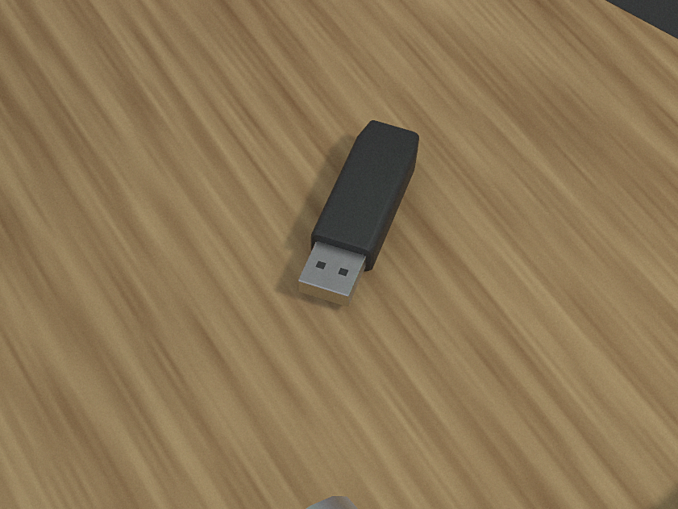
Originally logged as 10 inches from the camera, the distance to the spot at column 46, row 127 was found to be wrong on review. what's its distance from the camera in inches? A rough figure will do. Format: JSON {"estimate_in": 13}
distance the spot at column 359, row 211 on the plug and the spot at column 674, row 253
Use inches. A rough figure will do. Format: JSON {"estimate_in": 3}
